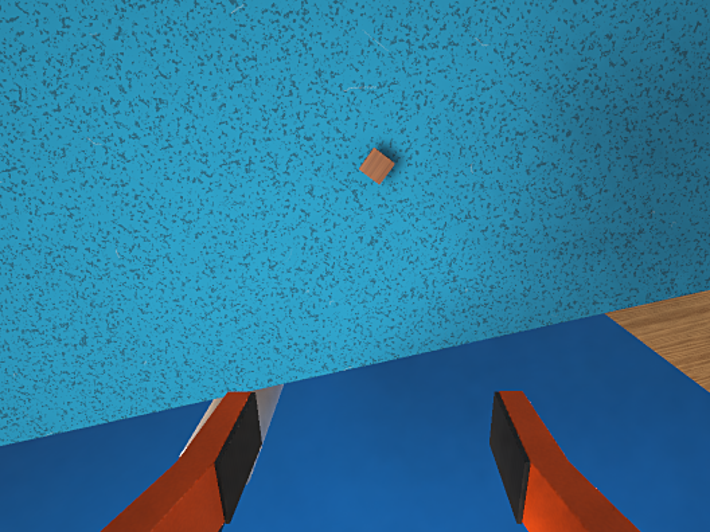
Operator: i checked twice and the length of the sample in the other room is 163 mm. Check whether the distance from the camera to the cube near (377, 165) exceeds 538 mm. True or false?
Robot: False
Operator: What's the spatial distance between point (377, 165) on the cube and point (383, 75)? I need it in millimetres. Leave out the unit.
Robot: 84
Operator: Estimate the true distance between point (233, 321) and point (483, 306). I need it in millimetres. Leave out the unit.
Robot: 284
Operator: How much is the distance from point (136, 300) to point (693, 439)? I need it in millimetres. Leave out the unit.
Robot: 793
